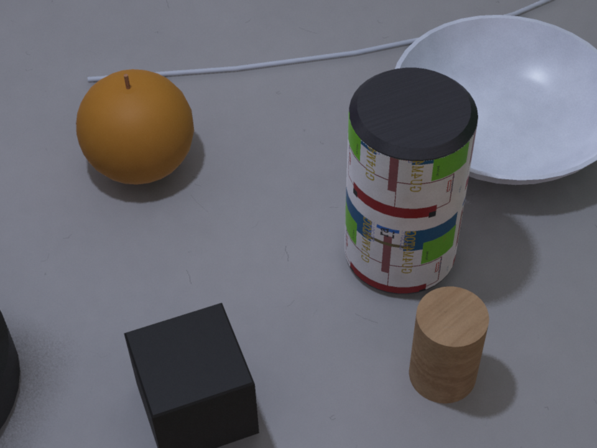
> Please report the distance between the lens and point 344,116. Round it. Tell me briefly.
Roughly 71 cm from the viewpoint.
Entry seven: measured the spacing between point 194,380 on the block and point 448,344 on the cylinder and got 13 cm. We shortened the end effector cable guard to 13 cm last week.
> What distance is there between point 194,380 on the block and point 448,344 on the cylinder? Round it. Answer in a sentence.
I get 13 cm.
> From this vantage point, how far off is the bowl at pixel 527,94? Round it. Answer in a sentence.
The camera is 74 cm from the bowl at pixel 527,94.
